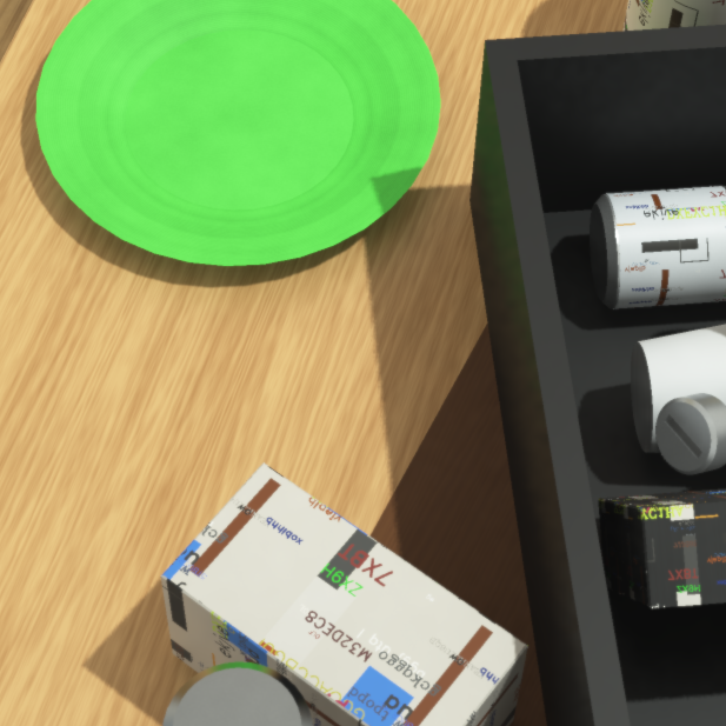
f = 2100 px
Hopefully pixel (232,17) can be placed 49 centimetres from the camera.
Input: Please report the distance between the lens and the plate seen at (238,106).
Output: 104.3 centimetres
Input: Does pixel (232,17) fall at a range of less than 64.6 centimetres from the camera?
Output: no
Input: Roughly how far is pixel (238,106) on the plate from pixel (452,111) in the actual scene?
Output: 10.7 centimetres
